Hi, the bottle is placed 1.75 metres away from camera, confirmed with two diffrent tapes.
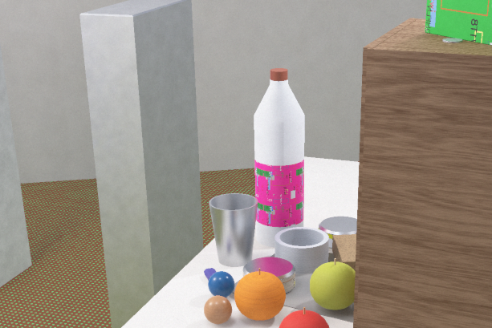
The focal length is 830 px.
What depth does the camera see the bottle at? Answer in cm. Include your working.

Distance from the camera = 175.0 cm (from the question)
So the depth is 175.0 cm.
